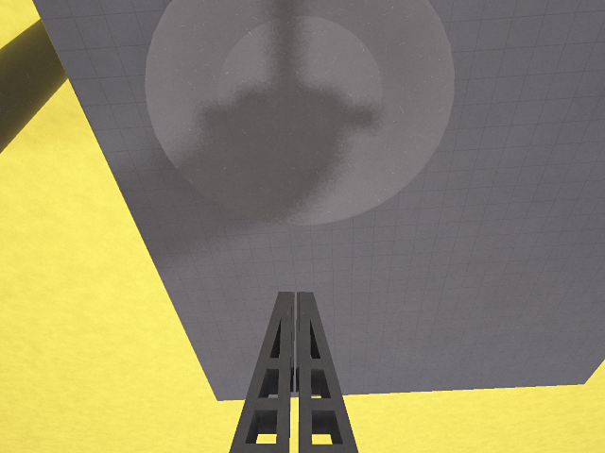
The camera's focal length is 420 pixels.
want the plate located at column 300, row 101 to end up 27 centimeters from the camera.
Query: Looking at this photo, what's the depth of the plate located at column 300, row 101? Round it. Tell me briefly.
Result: Roughly 30 centimeters from the viewpoint.
